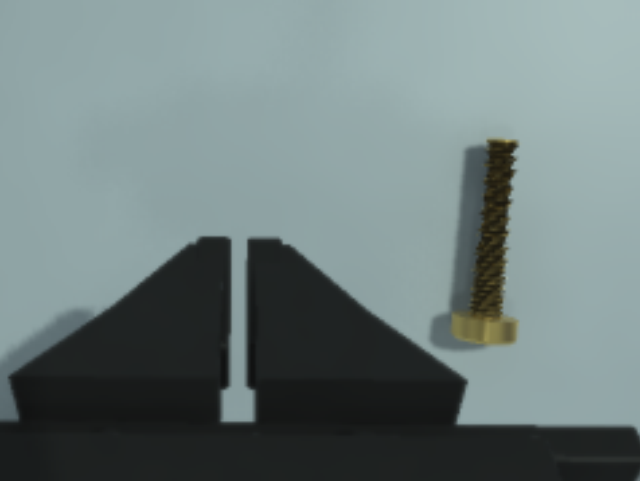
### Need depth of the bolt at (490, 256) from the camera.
~244 millimetres

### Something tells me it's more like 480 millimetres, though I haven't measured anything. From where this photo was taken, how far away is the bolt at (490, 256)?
~244 millimetres

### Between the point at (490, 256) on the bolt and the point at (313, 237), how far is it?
~53 millimetres

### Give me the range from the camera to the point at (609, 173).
~255 millimetres

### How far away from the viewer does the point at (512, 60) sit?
~252 millimetres

